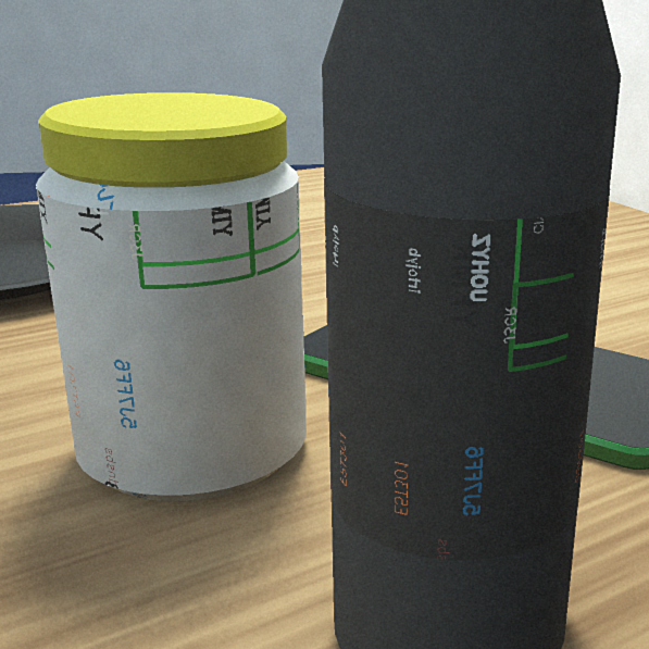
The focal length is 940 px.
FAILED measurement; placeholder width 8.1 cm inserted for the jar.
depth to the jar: 25.8 cm.
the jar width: 7.1 cm.
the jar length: 12.5 cm.
